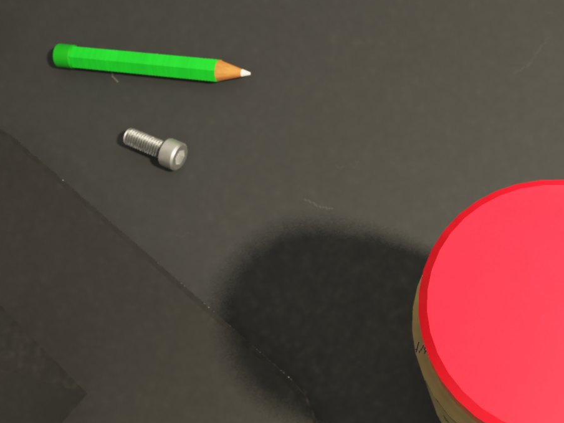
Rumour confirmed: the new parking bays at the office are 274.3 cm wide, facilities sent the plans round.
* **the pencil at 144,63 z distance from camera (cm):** 34.3
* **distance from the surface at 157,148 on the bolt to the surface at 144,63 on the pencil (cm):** 4.2
